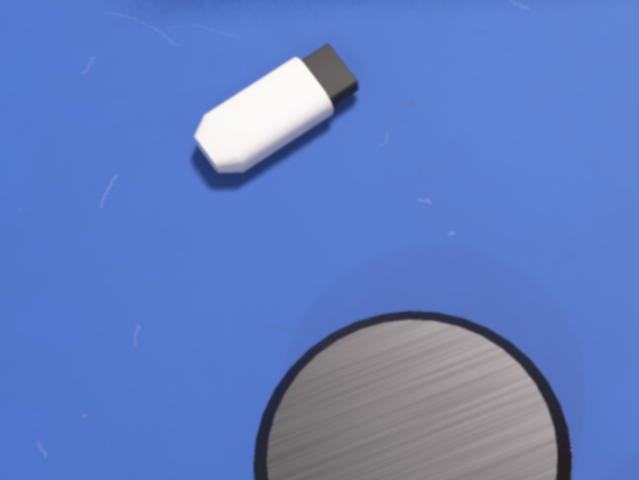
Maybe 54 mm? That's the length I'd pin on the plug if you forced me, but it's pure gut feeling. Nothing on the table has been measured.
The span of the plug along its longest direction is 49 mm.
